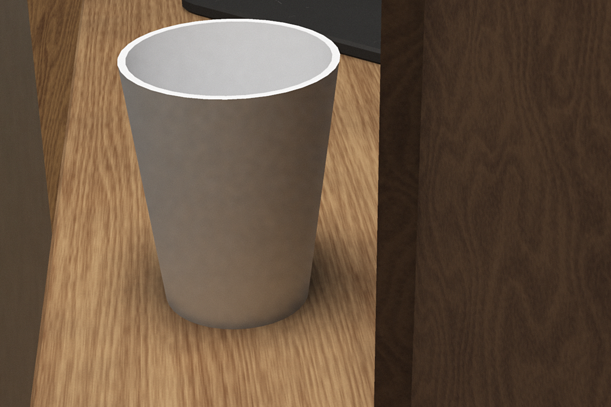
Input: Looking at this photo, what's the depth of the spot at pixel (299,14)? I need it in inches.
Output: 34.6 in.
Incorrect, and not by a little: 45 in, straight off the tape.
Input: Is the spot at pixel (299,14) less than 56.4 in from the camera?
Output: Yes.
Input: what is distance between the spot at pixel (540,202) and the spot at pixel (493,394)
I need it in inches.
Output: 3.1 in.
